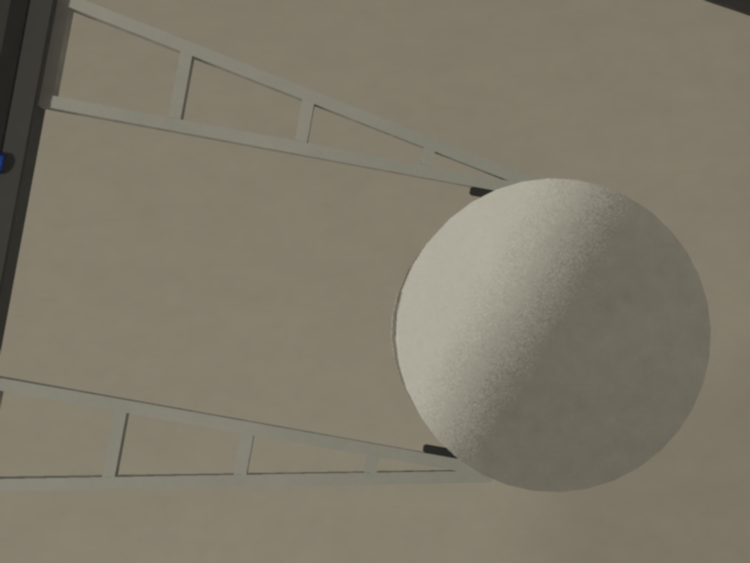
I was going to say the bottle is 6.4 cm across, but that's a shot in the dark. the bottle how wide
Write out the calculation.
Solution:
Distance from the camera ≈ 47.2 cm
Opposite edges: (429, 429), (678, 242)
Apparent size = √((678 − 429)² + (429 − 242)²) = 311 px
Focal length ≈ 2470 px
Actual size = distance from the camera × apparent size / focal length = 47.2 × 311 / 2470 = 5.9 cm
